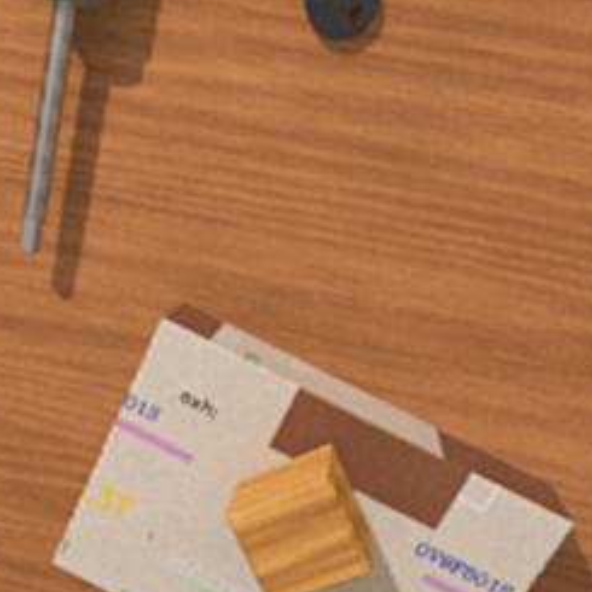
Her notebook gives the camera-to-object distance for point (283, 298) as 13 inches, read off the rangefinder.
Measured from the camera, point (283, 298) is 13 inches away.
